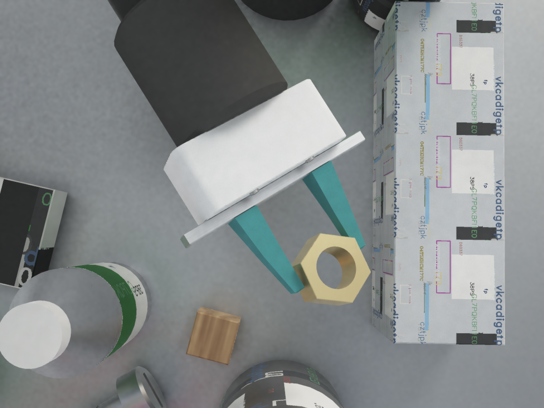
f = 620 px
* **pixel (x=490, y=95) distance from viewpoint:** 365 millimeters.
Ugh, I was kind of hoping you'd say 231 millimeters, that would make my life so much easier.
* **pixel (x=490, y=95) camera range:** 365 millimeters.
